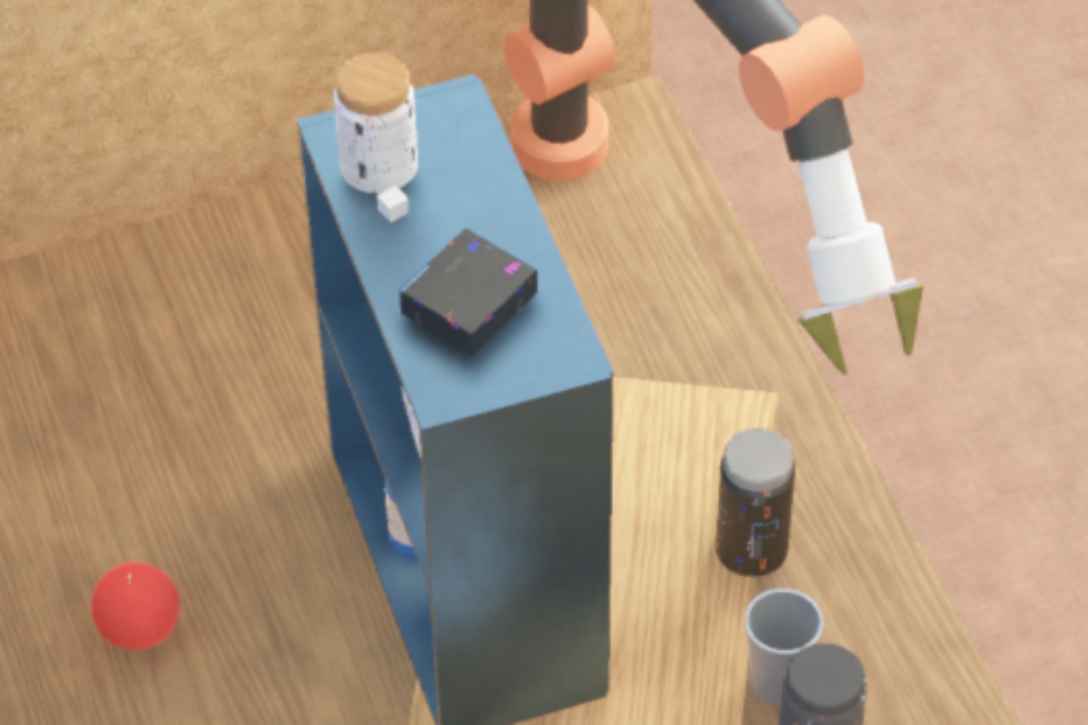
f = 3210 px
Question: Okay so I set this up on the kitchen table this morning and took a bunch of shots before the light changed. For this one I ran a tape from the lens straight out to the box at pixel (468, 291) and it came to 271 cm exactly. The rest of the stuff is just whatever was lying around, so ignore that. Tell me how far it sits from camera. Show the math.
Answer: Distance from the camera ≈ 271.0 cm, as given
There's nothing to calculate: the depth is 271.0 cm.
